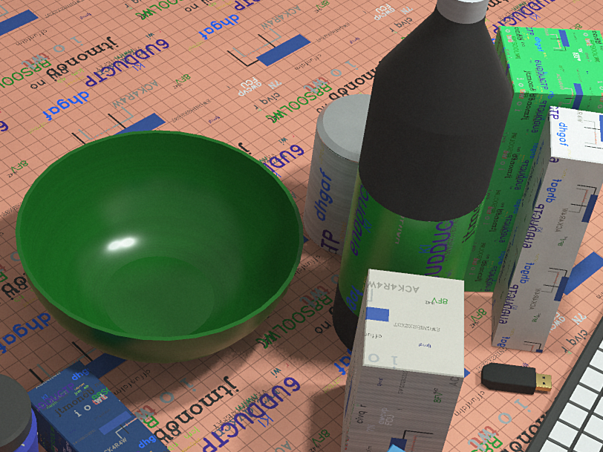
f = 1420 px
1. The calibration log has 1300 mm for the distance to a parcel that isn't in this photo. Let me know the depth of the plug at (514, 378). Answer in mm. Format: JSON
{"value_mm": 1014}
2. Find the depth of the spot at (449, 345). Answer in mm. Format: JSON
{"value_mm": 880}
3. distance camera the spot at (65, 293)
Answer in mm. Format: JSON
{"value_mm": 1018}
